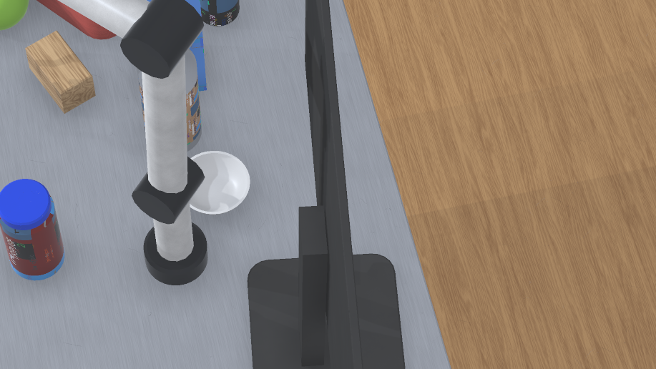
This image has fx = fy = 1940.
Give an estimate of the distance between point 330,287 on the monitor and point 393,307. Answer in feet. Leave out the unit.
0.9
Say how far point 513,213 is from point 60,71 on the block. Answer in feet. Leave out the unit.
3.6
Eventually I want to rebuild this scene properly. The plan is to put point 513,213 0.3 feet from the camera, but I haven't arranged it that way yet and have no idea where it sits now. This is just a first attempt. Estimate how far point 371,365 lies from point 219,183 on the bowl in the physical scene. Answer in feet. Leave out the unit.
1
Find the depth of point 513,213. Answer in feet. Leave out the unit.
10.5
